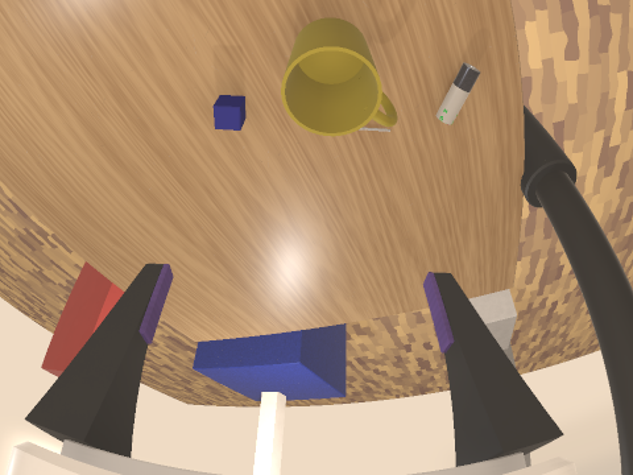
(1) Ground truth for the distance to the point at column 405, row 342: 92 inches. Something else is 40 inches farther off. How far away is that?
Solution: 132 inches
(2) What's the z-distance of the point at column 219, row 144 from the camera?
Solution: 13.6 inches
